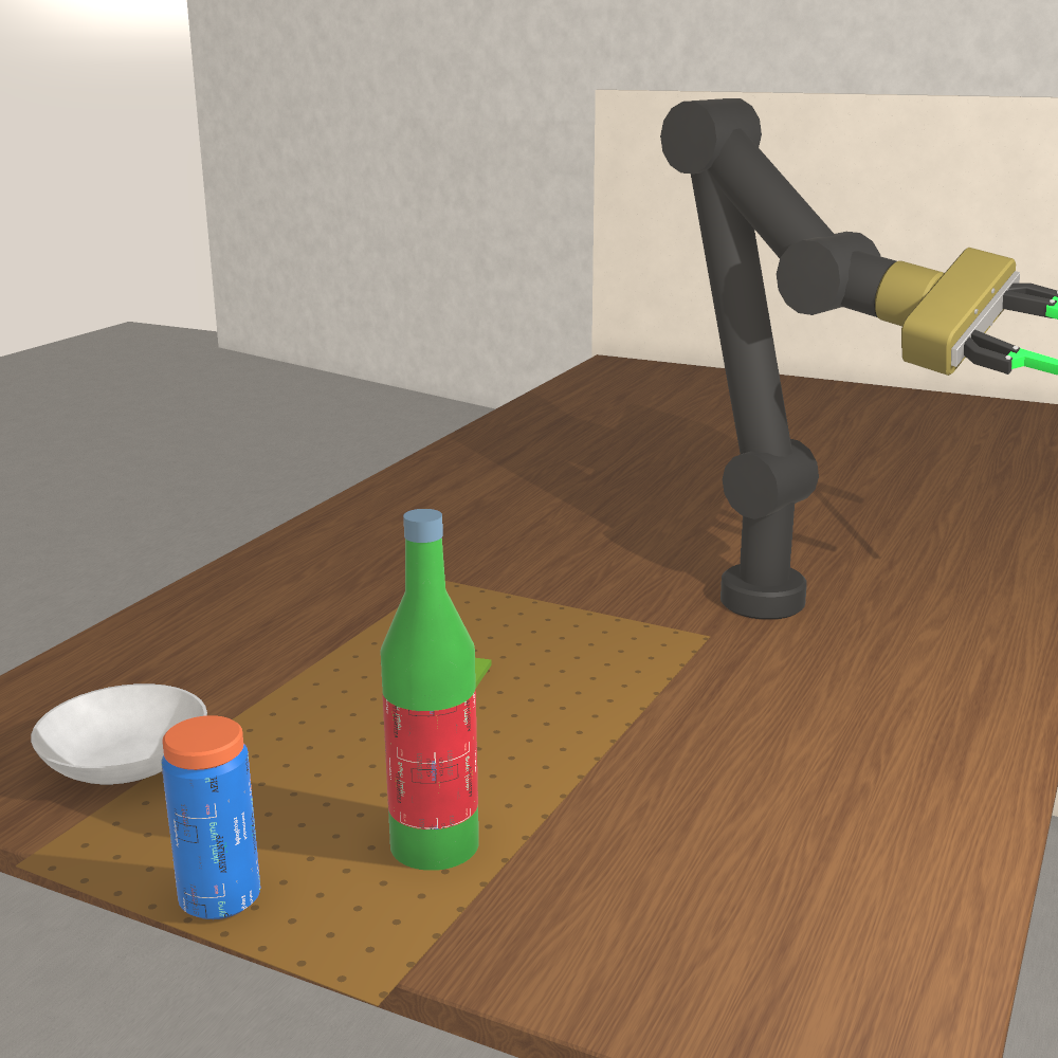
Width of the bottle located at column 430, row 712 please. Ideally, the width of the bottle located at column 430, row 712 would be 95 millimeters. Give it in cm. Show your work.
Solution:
Distance from the camera ≈ 104.6 cm
Edge pixels: (381, 691), (476, 688)
Span in the image = √((476 − 381)² + (691 − 688)²) = 95 px
Focal length ≈ 1300 px
Physical span = distance from the camera × span in the image / focal length = 104.6 × 95 / 1300 = 7.6 cm
